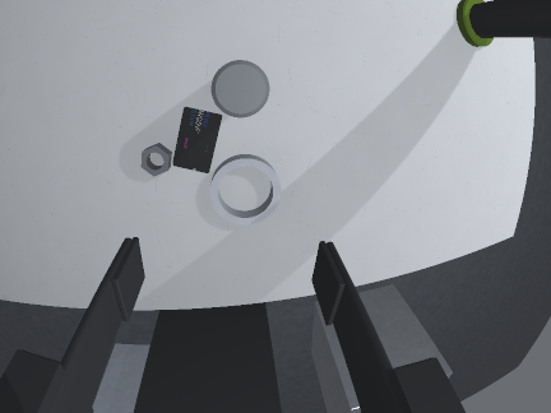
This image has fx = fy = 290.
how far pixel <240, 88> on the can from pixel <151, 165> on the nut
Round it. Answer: 20 cm.
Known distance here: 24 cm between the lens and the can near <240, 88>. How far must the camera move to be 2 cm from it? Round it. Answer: 22 cm.
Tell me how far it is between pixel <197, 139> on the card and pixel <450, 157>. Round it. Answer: 43 cm.
